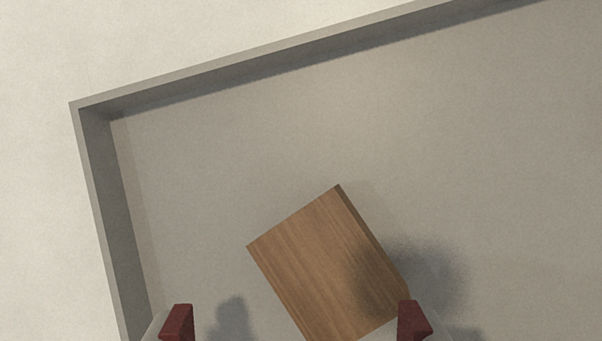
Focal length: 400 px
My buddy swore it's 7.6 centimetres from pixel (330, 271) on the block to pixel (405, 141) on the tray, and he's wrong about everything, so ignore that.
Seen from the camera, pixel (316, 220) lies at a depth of 16.7 centimetres.
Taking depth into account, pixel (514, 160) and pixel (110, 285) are 19.9 centimetres apart.
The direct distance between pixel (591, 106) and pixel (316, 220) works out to 13.2 centimetres.
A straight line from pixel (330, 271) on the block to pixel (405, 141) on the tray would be 7.1 centimetres long.
